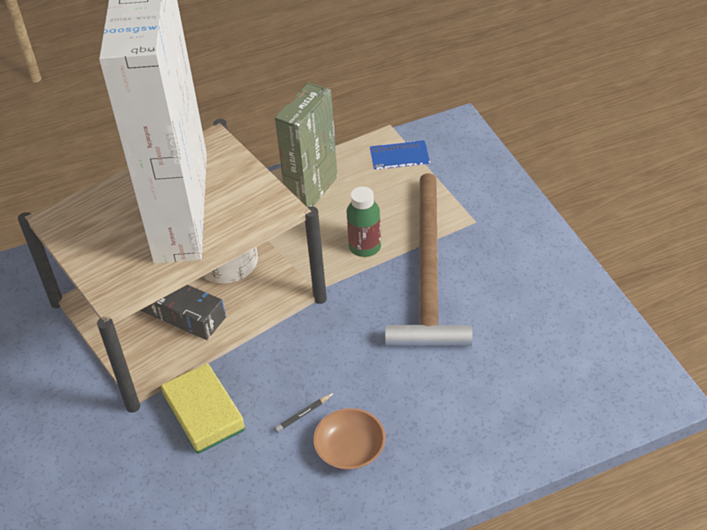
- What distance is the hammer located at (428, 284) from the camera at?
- 5 feet.
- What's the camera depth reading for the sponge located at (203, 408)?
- 4 feet.
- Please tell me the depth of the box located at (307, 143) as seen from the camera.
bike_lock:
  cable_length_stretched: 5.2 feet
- 5 feet.
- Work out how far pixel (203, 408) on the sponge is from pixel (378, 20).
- 7 feet.
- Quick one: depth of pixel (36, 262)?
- 5 feet.
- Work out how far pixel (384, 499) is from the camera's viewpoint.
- 4 feet.
